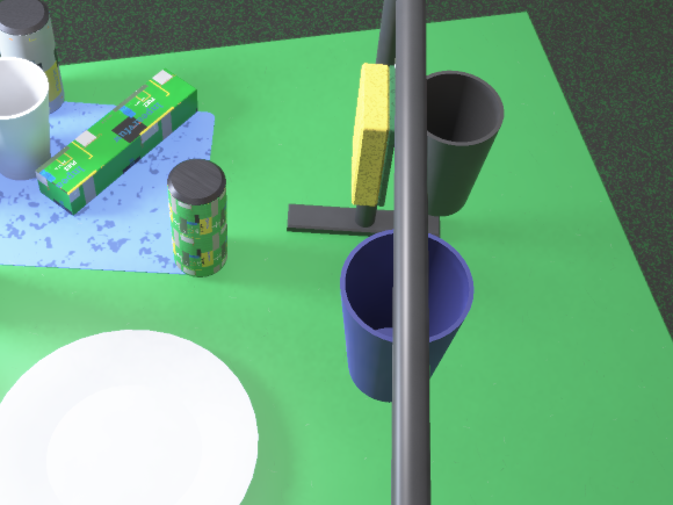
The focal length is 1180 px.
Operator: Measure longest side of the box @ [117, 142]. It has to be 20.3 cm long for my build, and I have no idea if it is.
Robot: 18.9 cm
